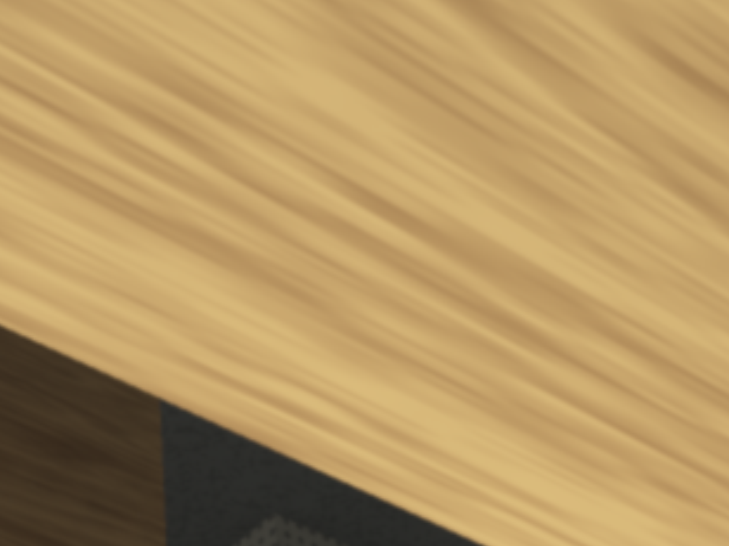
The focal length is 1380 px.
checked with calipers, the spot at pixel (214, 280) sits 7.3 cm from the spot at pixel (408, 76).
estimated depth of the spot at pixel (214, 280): 34.3 cm
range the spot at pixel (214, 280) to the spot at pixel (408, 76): 7.3 cm
